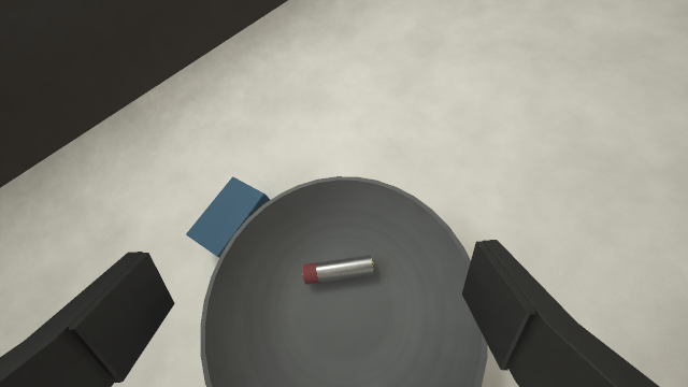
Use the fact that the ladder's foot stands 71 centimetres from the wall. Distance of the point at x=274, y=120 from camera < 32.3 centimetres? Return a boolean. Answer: true
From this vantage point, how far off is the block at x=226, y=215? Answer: 19.4 centimetres
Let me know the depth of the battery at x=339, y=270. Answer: 18 centimetres
